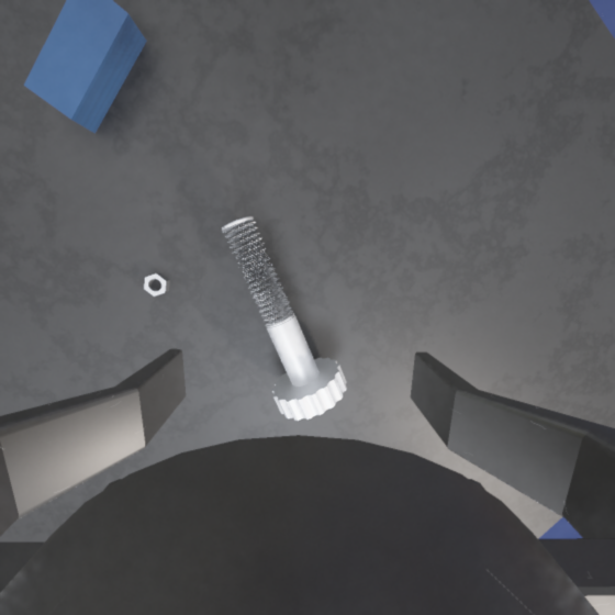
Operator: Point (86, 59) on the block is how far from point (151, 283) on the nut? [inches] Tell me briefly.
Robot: Estimated: 4.6 inches.
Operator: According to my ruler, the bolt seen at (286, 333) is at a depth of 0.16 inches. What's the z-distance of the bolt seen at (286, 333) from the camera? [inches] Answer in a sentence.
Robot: I think there's been a mix-up: it looks like 6.4 inches, not 0.16 inches.
